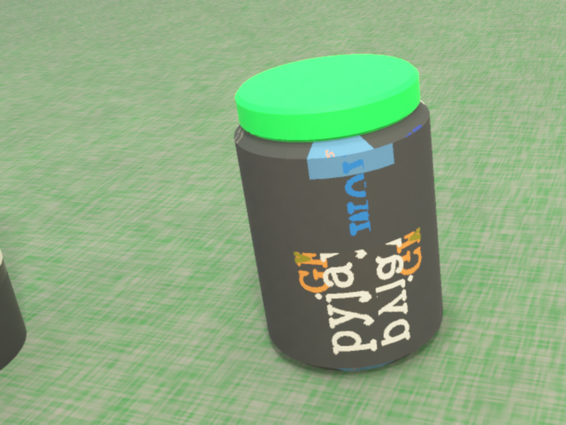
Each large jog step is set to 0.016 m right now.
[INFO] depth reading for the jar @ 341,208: 0.339 m
